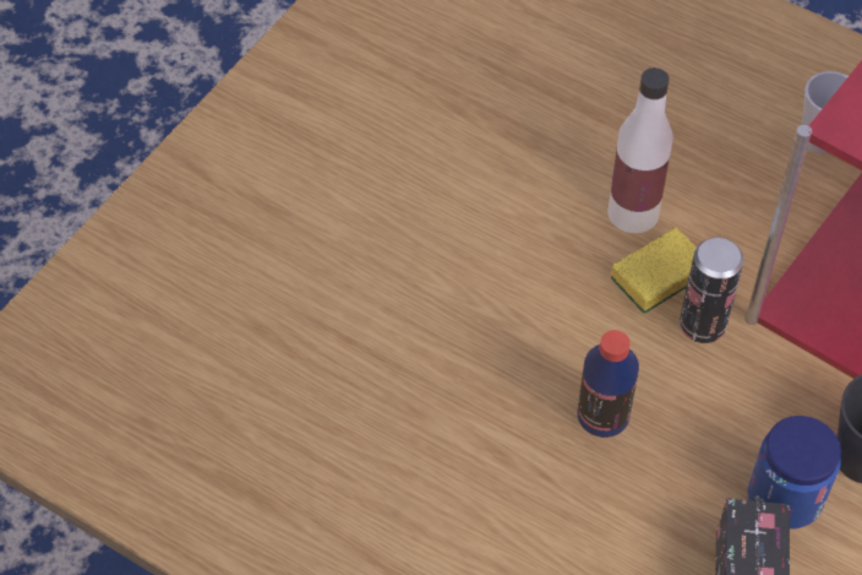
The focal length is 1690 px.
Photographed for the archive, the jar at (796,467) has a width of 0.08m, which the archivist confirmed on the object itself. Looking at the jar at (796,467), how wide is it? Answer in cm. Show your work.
True size ≈ 8.0 cm (your figure)
There's nothing to calculate: the width is 8.0 cm.
